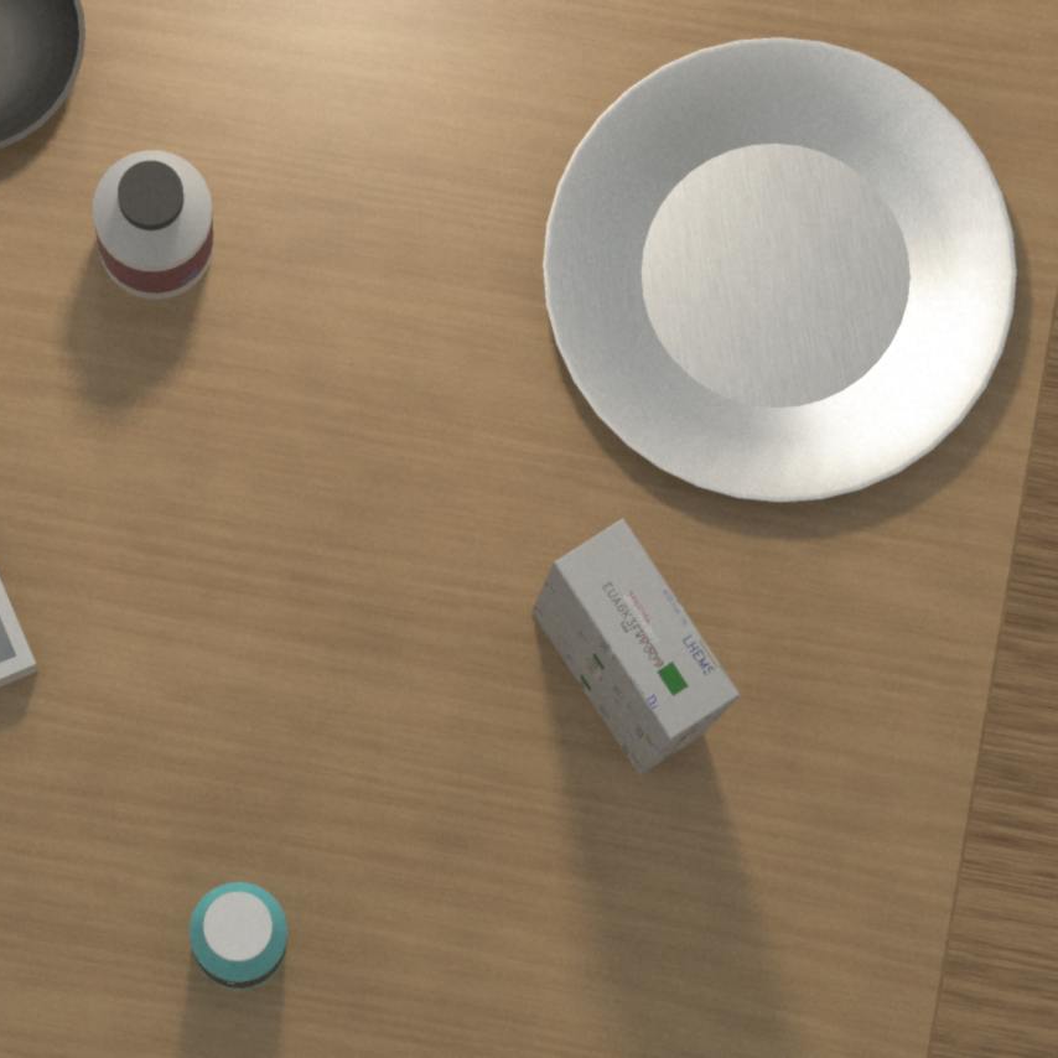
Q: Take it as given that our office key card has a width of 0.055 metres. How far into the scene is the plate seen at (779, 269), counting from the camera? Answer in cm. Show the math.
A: Actual size ~ 22.2 cm
Edge pixels: (613, 103), (945, 435)
Size in the image = sqrt((945 - 613)**2 + (435 - 103)**2) = 470 px
Focal length ~ 4670 px
Distance from the camera = focal length * actual size / size in the image = 4670 * 22.2 / 470 = 220.6 cm
